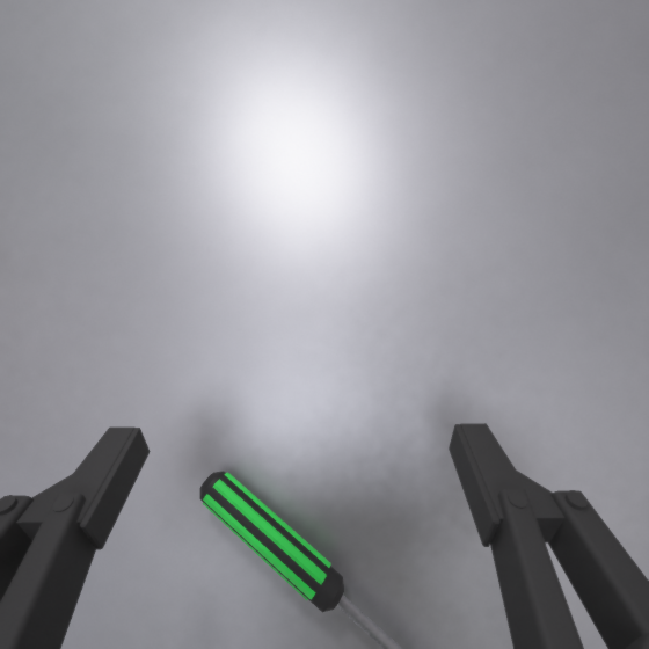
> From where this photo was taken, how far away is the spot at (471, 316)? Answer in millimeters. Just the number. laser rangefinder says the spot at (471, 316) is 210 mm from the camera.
210
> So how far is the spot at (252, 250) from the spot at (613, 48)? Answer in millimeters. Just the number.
265
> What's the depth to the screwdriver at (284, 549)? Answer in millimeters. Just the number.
182
